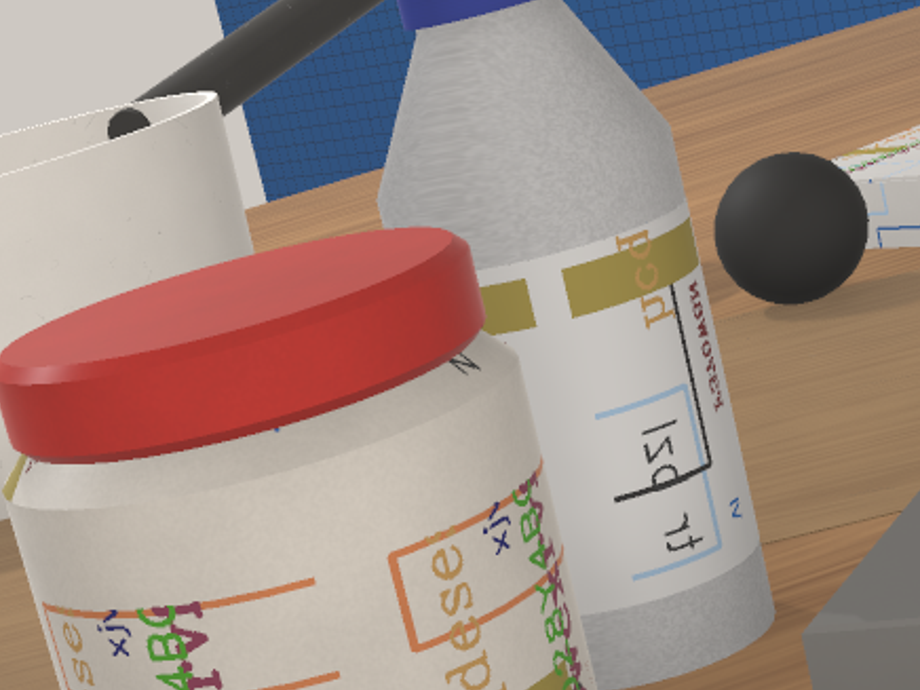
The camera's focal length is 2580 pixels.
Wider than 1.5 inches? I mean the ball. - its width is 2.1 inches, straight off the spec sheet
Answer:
yes
